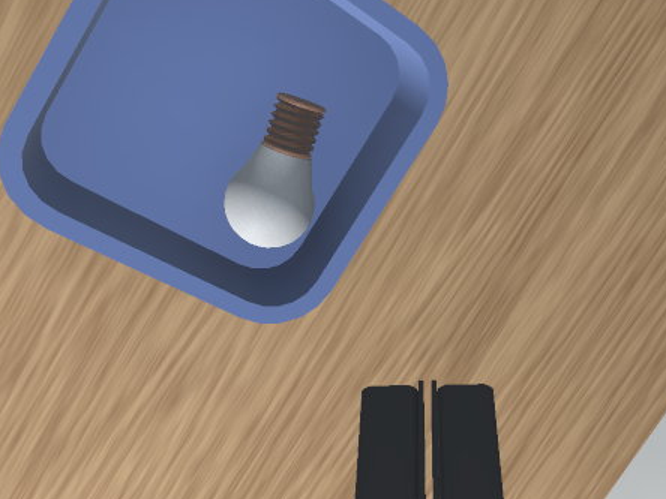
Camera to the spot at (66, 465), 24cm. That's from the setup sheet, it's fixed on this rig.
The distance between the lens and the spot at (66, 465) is 24cm.
